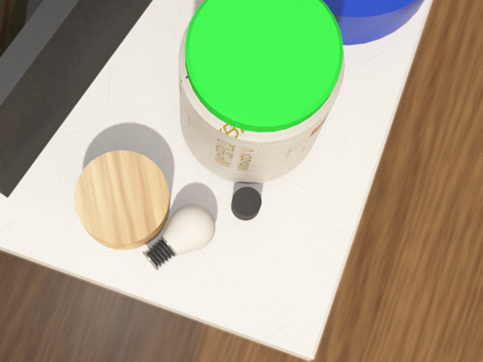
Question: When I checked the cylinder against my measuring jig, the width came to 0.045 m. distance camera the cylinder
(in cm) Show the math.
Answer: Real span: about 4.5 cm, as given
Edge pixels: (80, 221), (165, 178)
Span in the image = sqrt((165 - 80)^2 + (221 - 178)^2) = 95 px
Focal length: about 1110 px
Depth = focal length * real span / span in the image = 1110 * 4.5 / 95 = 52.6 cm
